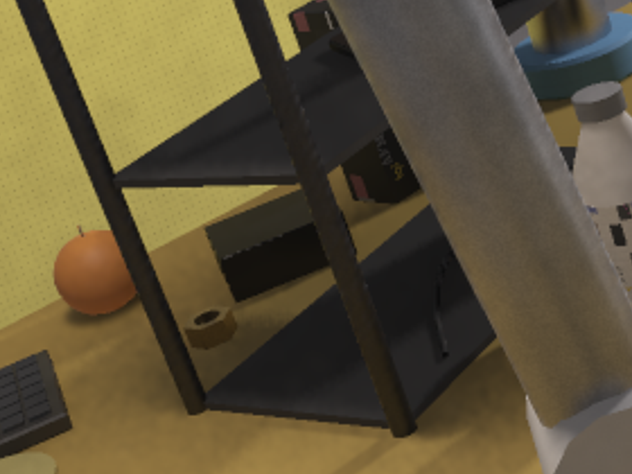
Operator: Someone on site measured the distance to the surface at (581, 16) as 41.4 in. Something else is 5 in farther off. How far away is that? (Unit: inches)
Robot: It works out to 46.4 in.
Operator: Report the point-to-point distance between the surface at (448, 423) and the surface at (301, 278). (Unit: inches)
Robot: It comes to 9 in.
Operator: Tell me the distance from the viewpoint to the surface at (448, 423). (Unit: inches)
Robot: That's 28.3 in.
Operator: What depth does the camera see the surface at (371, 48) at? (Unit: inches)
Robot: The depth is 17.6 in.
